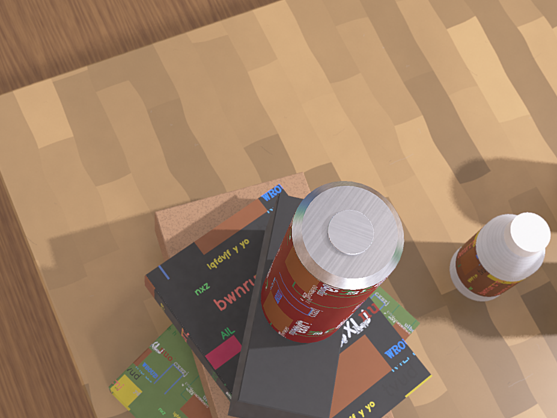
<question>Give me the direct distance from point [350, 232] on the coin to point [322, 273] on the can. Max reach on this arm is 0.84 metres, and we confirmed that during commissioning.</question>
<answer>0.02 metres.</answer>
